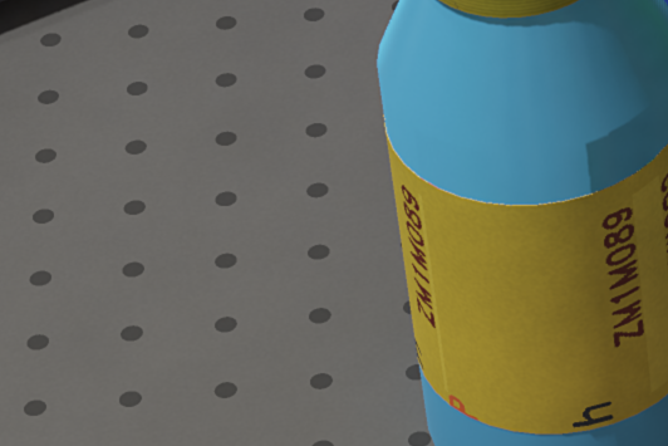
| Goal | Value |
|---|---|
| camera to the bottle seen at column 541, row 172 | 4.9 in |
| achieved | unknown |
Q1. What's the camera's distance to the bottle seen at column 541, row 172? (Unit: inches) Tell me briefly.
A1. I'd estimate 27.7 in.

